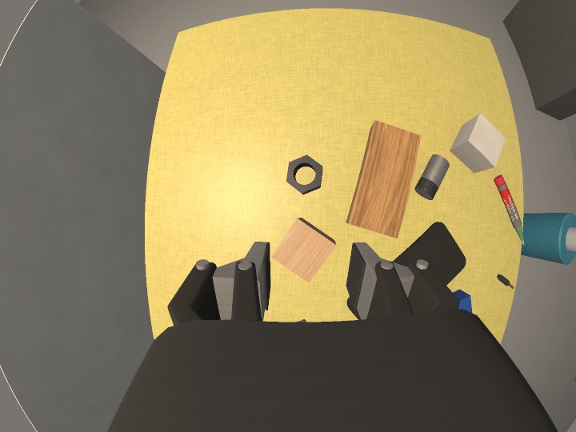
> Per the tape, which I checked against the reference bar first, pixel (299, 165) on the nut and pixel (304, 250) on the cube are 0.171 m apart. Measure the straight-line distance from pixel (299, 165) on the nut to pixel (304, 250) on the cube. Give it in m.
0.171 m
